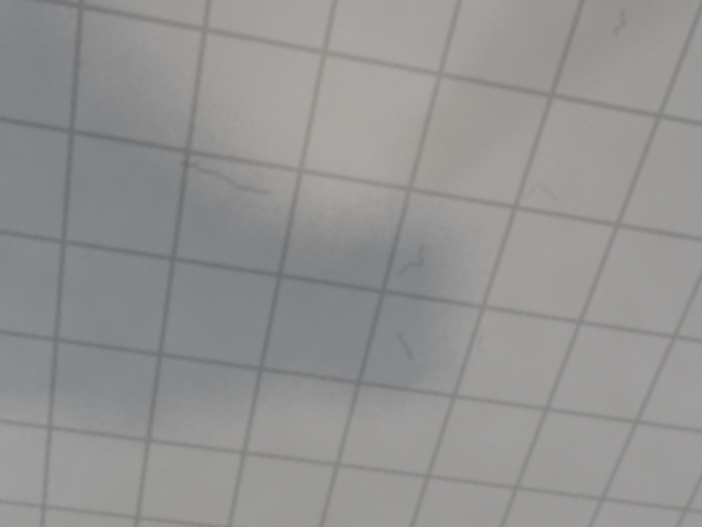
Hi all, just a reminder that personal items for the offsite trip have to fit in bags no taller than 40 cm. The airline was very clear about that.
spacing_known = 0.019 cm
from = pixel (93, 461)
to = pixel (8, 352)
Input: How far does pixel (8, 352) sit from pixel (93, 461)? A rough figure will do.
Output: 0.019 cm can't be right. It looks like about 3 cm.
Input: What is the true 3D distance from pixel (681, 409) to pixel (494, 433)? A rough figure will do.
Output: 5 cm.
